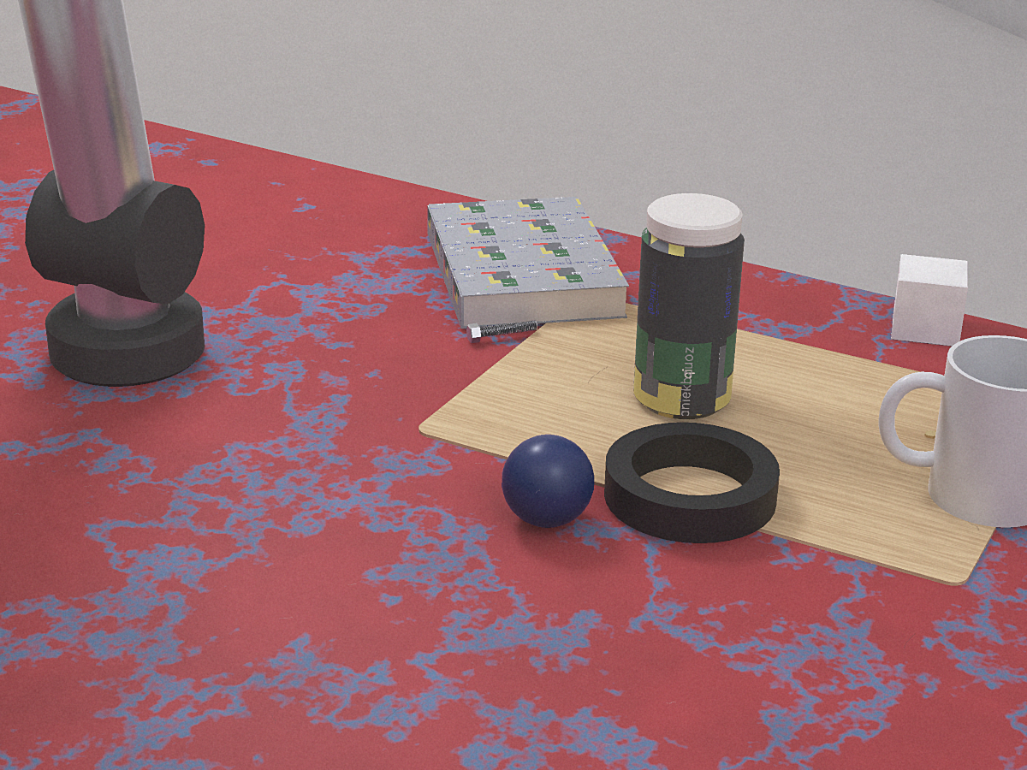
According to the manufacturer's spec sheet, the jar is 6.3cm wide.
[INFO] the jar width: 6.3cm
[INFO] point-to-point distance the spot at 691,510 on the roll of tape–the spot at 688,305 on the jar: 15.6cm
